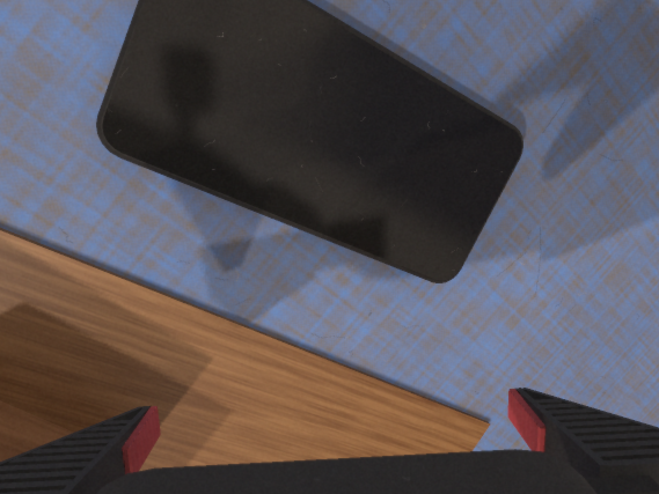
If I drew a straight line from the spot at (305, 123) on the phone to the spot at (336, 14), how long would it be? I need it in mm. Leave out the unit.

38

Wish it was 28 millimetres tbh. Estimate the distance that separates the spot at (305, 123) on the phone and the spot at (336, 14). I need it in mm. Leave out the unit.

38

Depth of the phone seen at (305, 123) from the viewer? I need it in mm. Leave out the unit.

165

